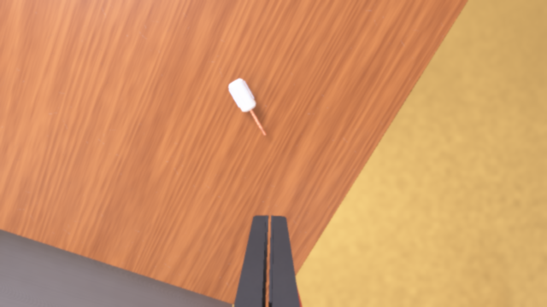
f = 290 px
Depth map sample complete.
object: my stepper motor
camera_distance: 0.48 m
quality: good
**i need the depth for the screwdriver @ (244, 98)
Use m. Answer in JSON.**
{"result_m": 0.383}

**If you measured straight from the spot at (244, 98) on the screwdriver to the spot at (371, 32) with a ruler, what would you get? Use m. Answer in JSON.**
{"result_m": 0.194}

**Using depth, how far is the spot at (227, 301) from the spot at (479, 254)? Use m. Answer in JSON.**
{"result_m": 1.568}

